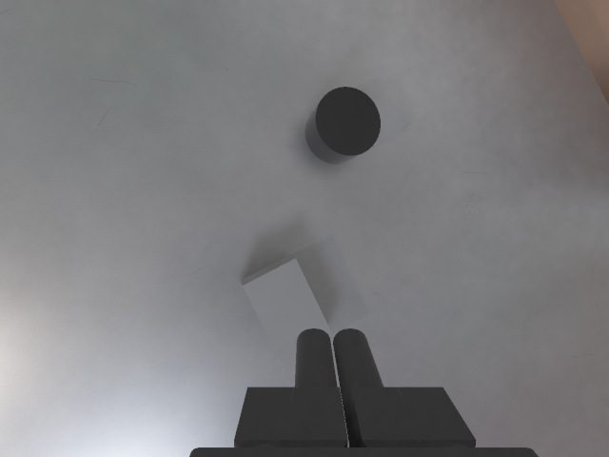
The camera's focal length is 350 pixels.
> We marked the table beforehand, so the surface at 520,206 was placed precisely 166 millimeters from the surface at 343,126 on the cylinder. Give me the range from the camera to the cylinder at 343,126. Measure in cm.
roughly 21.1 cm
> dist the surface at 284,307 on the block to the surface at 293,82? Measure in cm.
roughly 14.7 cm
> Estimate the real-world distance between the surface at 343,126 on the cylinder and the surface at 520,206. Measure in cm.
16.6 cm
